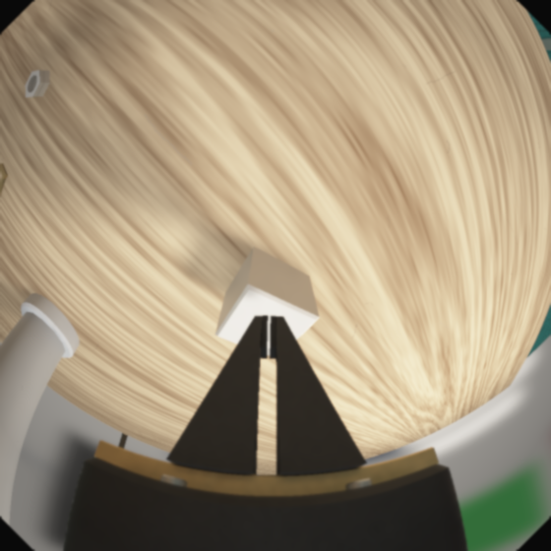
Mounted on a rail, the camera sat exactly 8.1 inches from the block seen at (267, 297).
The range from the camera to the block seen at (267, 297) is 8.1 inches.
